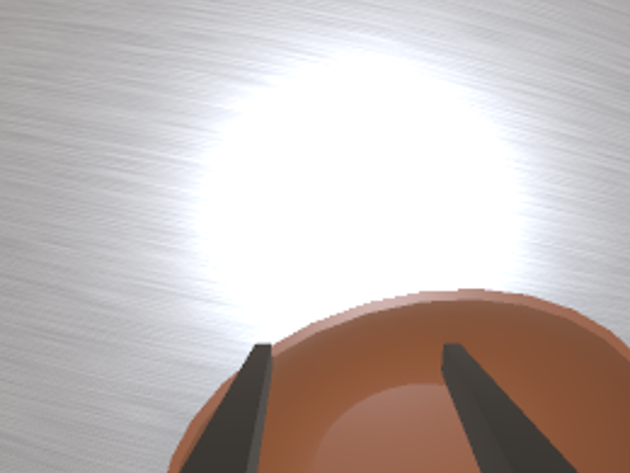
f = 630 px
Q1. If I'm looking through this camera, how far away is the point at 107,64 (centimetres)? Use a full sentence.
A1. Measured from the camera, the point at 107,64 is 18.9 centimeters away.

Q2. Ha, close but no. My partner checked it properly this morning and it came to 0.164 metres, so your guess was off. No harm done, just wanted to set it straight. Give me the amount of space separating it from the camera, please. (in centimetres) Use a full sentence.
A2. In camera coordinates, the point at 107,64 has a depth of 16.4 centimeters.

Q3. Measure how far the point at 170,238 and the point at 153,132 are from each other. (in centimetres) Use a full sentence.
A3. The direct distance between the point at 170,238 and the point at 153,132 works out to 3.1 centimeters.

